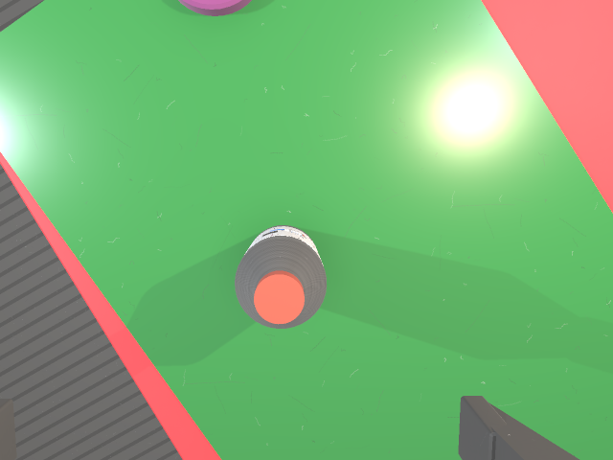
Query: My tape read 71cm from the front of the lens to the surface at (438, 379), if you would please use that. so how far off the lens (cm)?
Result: You said it's 71cm.
